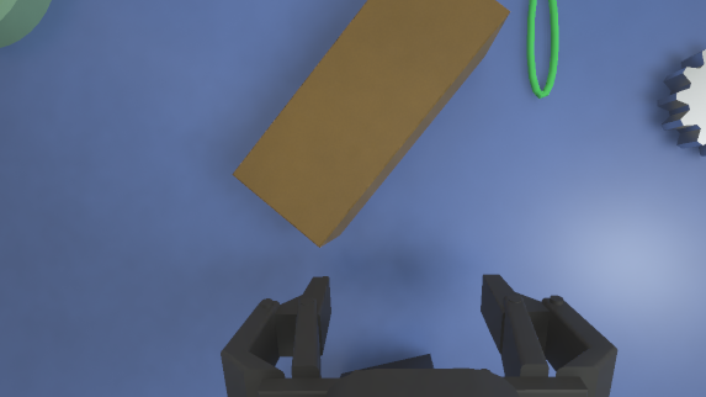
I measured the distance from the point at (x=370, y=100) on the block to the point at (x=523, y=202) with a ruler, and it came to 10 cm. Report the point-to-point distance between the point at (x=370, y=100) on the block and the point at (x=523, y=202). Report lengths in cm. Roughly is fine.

10 cm.

